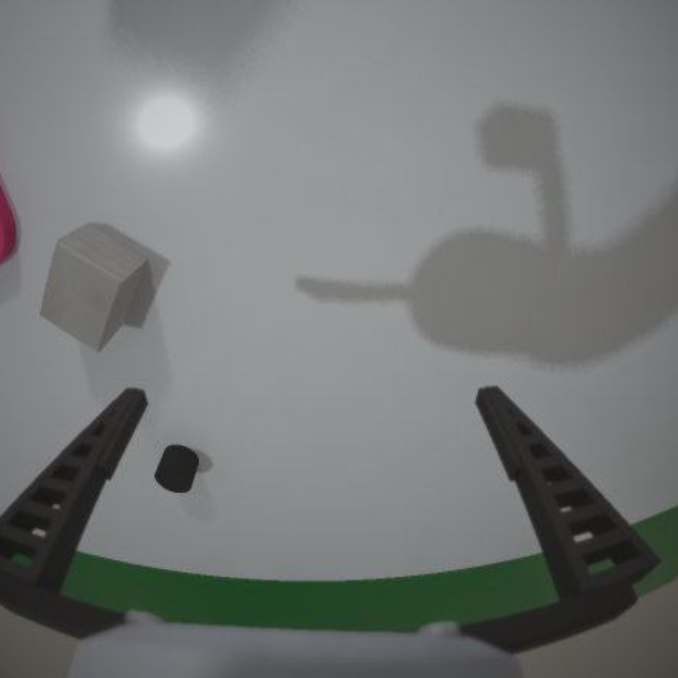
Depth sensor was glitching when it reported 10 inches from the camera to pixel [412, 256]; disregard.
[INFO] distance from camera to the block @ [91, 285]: 6 inches.
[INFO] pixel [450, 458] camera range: 10 inches.
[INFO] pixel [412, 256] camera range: 7 inches.
